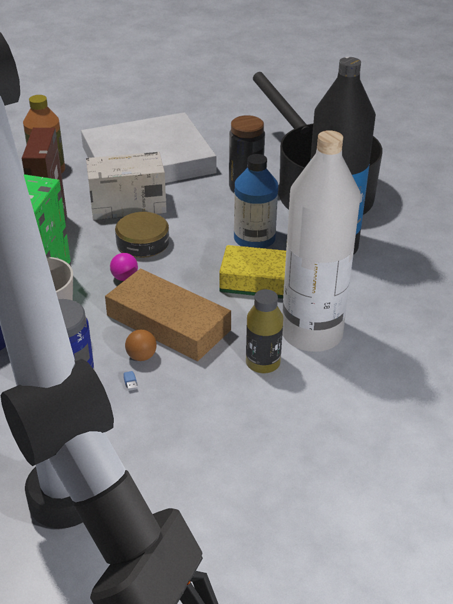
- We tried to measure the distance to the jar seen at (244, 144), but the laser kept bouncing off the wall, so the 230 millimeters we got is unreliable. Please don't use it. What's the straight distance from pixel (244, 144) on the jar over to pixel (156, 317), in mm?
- Approximately 392 millimeters.
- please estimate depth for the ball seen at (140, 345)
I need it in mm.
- Looks like 1157 millimeters.
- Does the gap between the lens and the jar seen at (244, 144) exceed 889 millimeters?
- yes
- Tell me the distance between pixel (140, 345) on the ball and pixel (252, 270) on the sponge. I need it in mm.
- Estimated: 222 millimeters.
